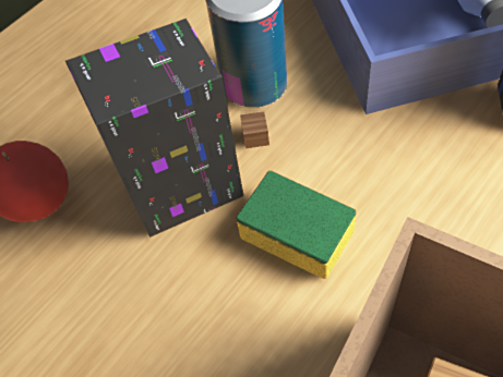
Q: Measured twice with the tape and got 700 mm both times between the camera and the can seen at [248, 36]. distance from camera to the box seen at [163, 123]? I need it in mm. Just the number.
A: 583
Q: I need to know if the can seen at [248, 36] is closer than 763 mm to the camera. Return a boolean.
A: true
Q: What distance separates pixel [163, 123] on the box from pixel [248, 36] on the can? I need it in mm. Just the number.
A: 172
